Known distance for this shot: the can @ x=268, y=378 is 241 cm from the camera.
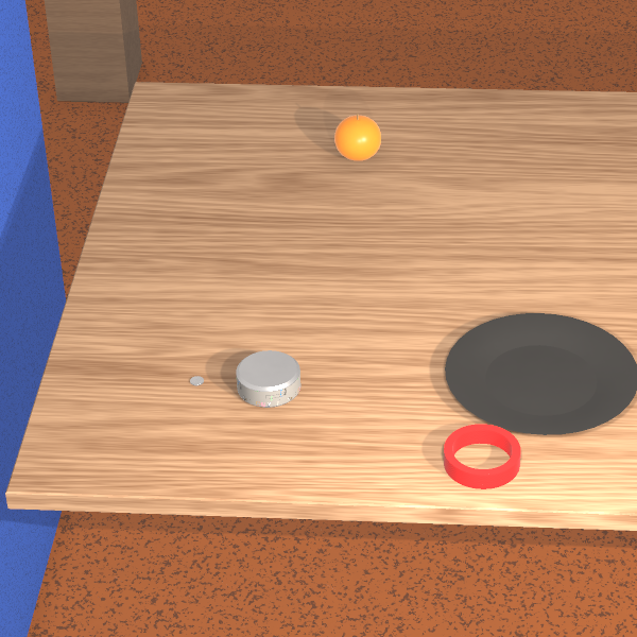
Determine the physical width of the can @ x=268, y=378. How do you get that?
Distance from the camera ≈ 241.0 cm, as given
Edges: (237, 379), (299, 379)
Apparent span = 299 - 237 = 62 px
Focal length ≈ 1830 px
Real span = distance from the camera · apparent span / focal length = 241.0 · 62 / 1830 = 8.2 cm
